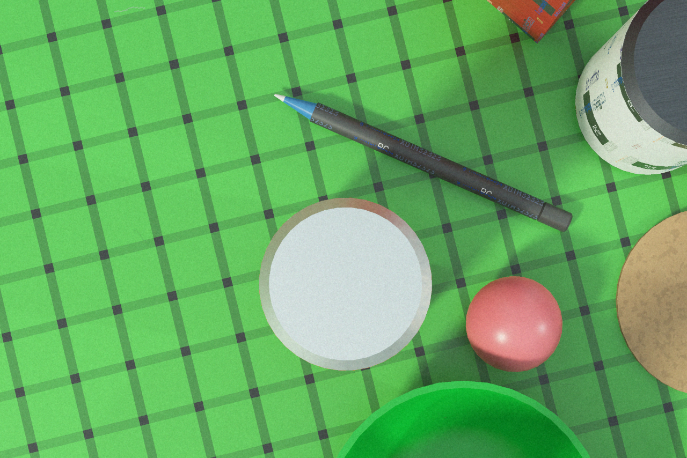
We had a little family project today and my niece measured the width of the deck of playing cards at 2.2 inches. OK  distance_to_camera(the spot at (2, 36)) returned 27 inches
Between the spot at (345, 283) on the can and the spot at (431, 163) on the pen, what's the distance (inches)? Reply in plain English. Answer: 5.2 inches
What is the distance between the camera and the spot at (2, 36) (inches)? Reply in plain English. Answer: The camera is 27 inches from the spot at (2, 36).
